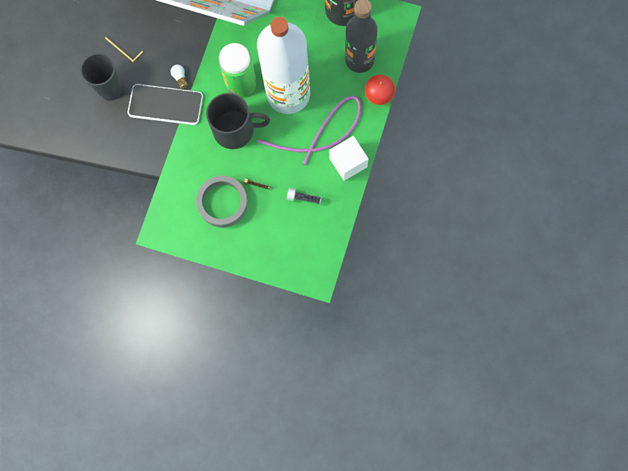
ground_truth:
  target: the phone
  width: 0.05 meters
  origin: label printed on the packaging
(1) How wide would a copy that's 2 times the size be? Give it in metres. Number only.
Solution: 0.1
